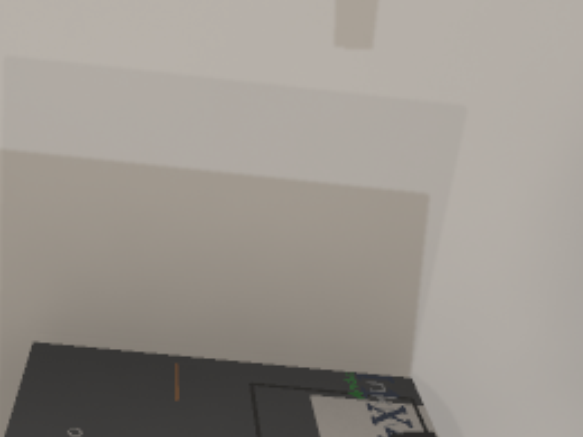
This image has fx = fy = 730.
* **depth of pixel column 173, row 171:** 0.139 meters
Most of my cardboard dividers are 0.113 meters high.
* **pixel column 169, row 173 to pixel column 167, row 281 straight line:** 0.024 meters
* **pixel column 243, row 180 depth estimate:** 0.141 meters
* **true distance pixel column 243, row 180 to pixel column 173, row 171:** 0.014 meters
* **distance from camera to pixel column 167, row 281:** 0.149 meters
